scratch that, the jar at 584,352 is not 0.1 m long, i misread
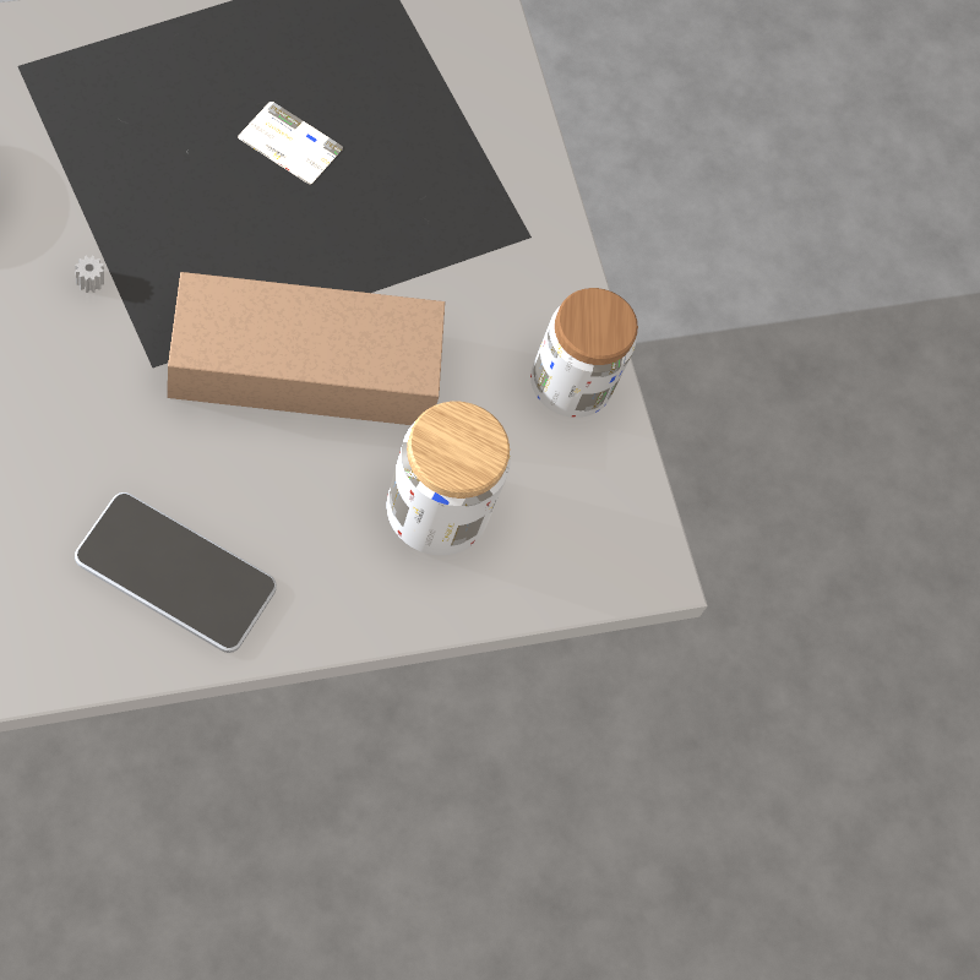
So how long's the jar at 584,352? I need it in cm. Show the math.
Depth ≈ 160.9 cm
Edges: (555, 412), (612, 292)
Size in pixels = √((612 - 555)² + (412 - 292)²) = 133 px
Focal length ≈ 1870 px
True size = depth × size in pixels / focal length = 160.9 × 133 / 1870 = 11.4 cm
